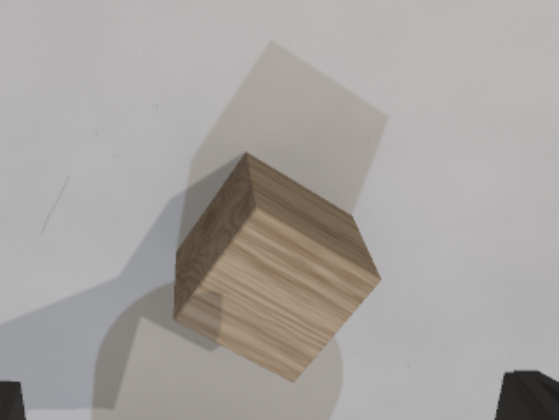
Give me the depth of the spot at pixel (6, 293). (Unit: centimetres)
22.7 cm
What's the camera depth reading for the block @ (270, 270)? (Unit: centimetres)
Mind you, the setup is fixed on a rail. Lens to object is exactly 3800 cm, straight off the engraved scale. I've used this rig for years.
About 18.8 cm, going by the photo. Is 3800 cm a typo?
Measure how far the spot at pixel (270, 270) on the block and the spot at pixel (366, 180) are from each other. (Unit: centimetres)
5.2 cm
